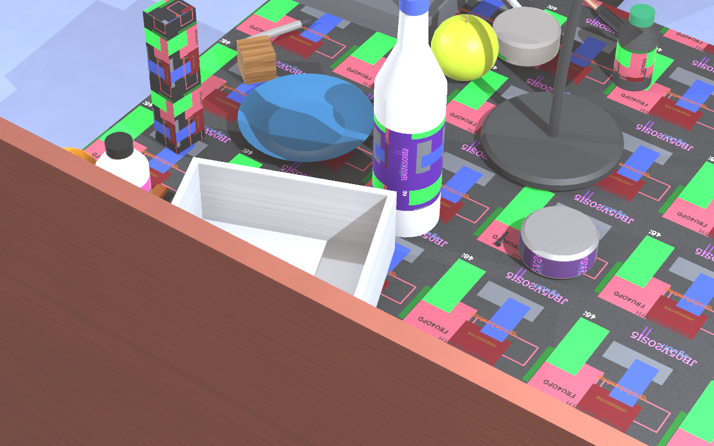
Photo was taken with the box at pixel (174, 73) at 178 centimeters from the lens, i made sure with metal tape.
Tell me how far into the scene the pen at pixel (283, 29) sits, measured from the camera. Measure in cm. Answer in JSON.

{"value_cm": 202}

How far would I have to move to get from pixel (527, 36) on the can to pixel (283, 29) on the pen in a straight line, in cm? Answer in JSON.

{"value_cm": 31}

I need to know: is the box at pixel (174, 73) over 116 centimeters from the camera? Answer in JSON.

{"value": true}

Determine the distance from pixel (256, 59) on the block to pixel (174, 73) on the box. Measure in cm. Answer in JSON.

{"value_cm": 17}

